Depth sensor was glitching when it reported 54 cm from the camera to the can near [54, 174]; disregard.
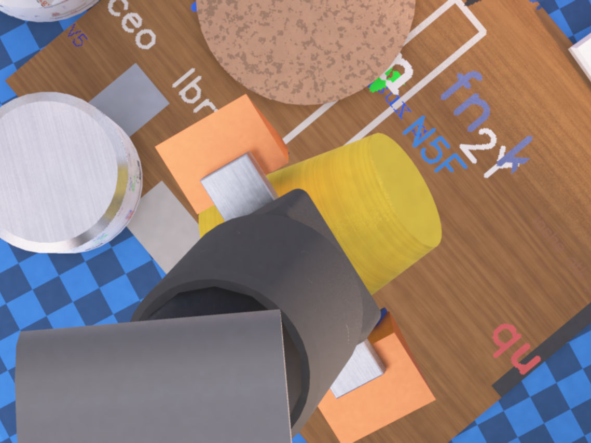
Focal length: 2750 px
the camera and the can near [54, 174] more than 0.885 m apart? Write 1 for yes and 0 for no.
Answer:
1
